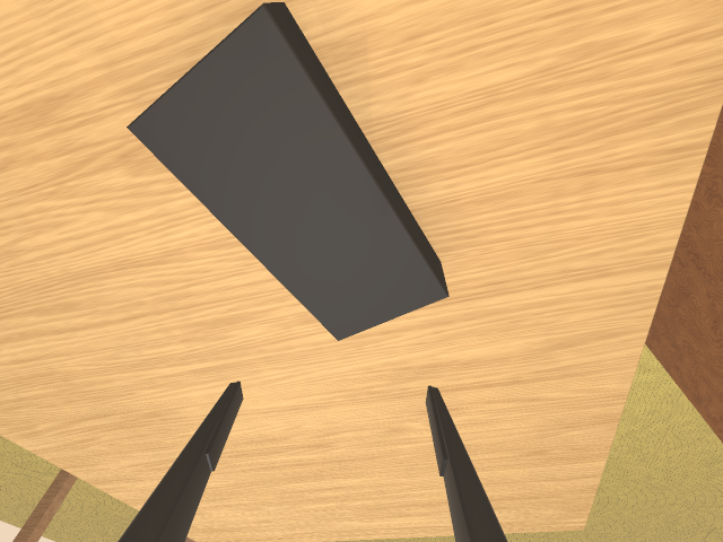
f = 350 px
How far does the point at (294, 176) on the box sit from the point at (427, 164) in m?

The distance is about 0.082 meters.

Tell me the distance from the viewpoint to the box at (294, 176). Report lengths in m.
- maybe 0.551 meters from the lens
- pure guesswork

Close to 0.172 meters.

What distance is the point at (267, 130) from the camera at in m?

The camera is 0.159 meters from the point at (267, 130).

